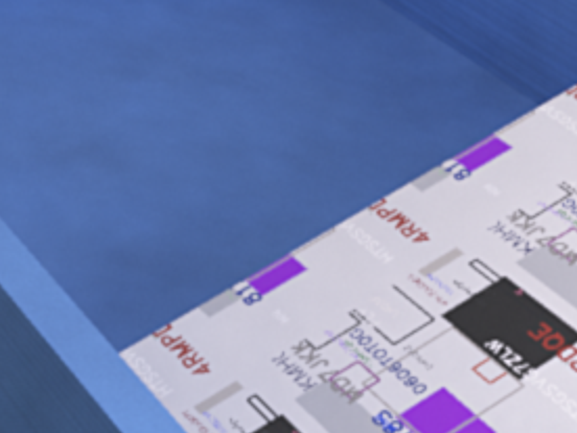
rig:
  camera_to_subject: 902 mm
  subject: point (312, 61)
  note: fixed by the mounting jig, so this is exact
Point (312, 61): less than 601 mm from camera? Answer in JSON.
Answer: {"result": false}
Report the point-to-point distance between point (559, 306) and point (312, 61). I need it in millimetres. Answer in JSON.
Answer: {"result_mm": 385}
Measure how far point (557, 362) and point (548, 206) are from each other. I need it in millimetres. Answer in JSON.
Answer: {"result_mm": 72}
